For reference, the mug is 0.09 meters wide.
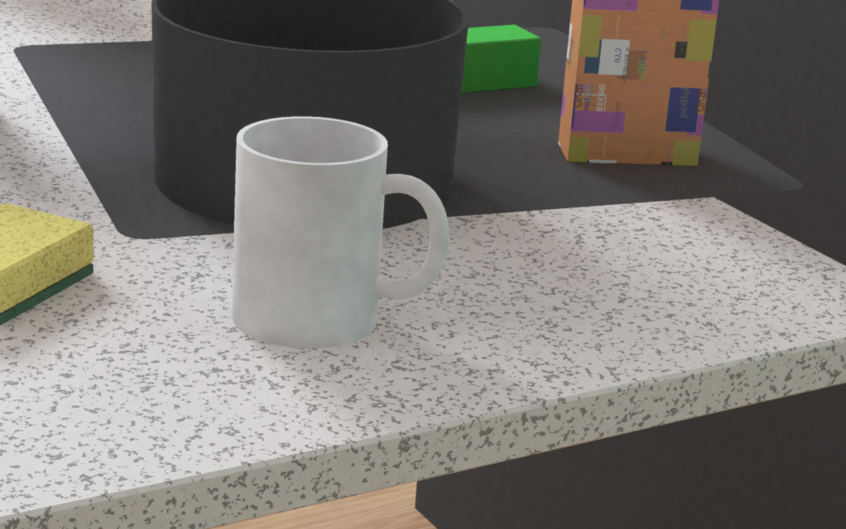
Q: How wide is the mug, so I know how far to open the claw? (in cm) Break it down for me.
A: Real span = 9.0 cm (given)
No estimate is needed, so the answer is 9.0 cm.
